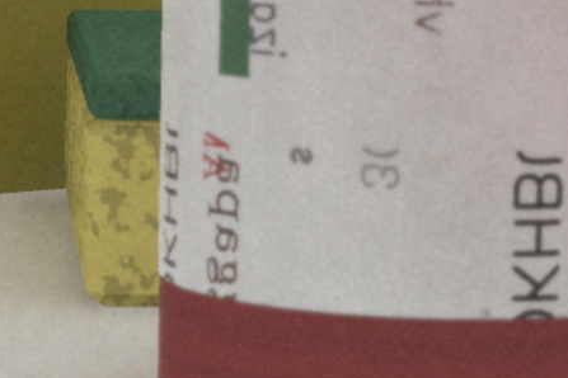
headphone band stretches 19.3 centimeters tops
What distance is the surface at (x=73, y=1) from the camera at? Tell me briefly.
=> The camera depth at the surface at (x=73, y=1) is 55.3 centimeters.
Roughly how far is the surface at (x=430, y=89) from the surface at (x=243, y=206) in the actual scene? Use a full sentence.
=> The distance from the surface at (x=430, y=89) to the surface at (x=243, y=206) is 2.4 centimeters.
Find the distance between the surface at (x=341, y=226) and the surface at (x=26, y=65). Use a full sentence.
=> In the real scene, the surface at (x=341, y=226) and the surface at (x=26, y=65) are separated by 21.4 centimeters, point to point.
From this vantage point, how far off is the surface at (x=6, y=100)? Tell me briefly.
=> The camera depth at the surface at (x=6, y=100) is 54.6 centimeters.
